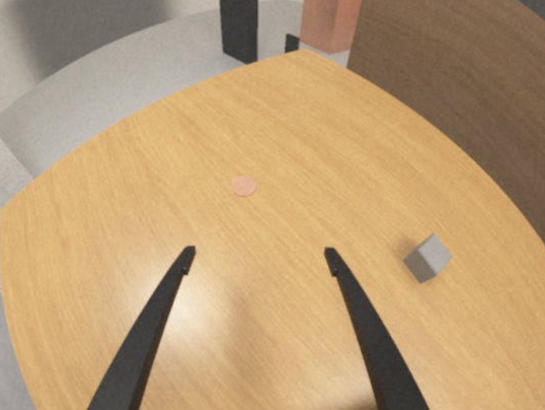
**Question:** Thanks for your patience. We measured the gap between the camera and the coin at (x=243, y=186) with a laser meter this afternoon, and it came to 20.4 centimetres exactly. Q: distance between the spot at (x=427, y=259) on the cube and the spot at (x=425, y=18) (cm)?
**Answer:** 44.6 centimetres.

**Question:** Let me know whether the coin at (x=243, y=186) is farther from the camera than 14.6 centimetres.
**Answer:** Yes.

